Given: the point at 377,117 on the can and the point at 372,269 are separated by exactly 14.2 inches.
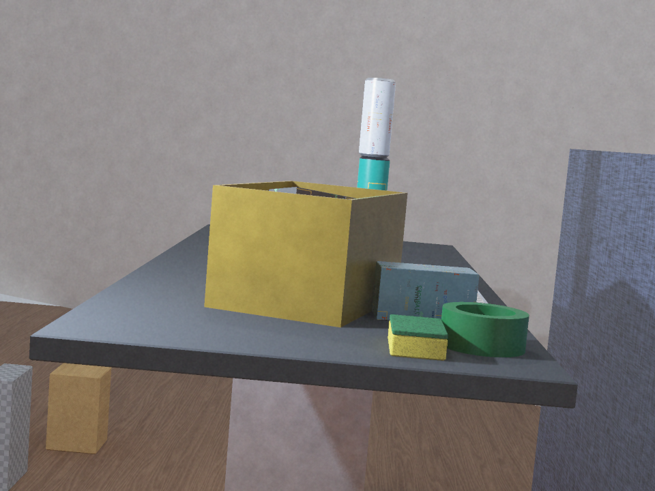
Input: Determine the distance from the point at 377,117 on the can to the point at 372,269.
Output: 14.2 inches
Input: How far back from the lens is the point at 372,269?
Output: 55.7 inches
